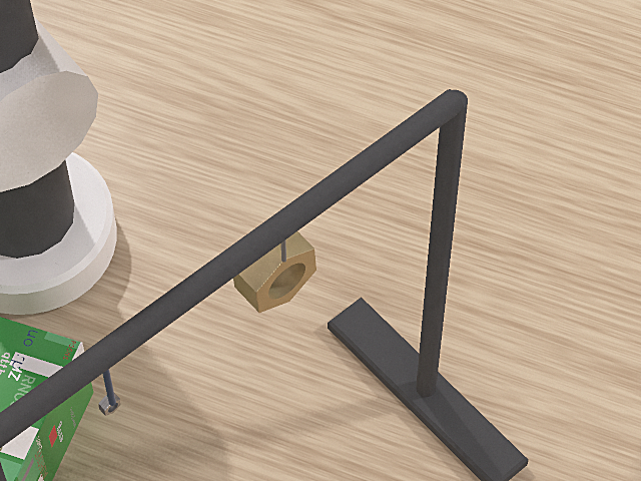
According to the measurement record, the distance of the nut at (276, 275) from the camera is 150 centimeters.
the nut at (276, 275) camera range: 150 centimeters
